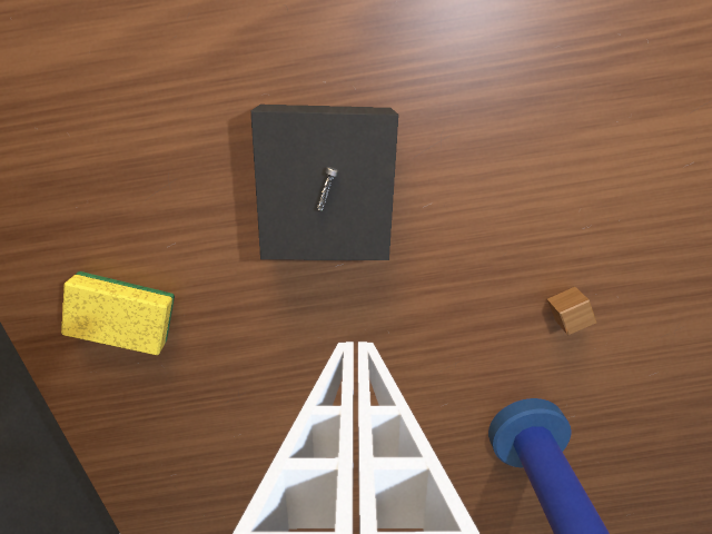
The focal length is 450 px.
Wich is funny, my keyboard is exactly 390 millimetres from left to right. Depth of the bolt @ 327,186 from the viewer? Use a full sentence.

The distance between the lens and the bolt @ 327,186 is 341 millimetres.

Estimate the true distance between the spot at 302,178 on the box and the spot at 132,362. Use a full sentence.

As the crow flies, the spot at 302,178 on the box to the spot at 132,362 is 280 millimetres.

